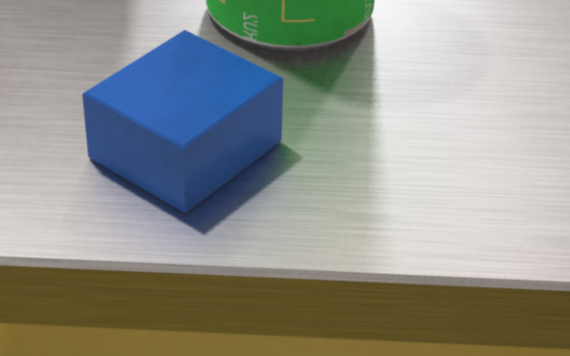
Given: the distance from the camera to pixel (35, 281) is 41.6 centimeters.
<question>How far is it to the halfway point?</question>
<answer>20.8 centimeters</answer>
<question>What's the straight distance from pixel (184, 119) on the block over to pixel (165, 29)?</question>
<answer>10 centimeters</answer>
